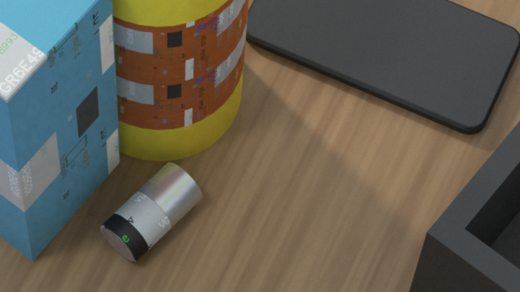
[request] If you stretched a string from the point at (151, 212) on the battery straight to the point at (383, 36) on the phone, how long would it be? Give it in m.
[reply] 0.168 m
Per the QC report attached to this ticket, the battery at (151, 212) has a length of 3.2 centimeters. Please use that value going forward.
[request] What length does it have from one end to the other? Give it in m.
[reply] 0.032 m
